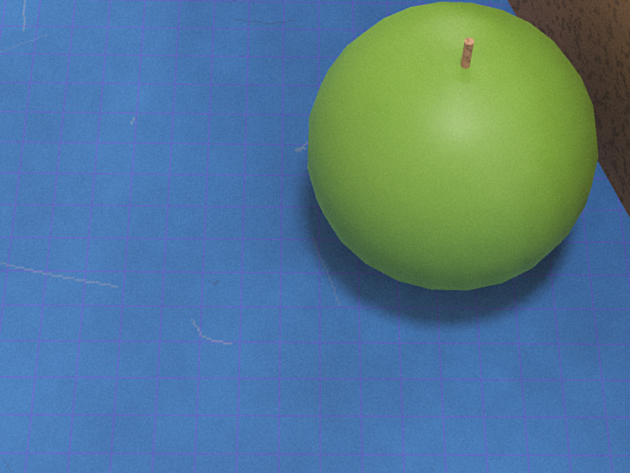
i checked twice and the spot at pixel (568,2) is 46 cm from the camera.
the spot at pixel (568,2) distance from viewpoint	46 cm.
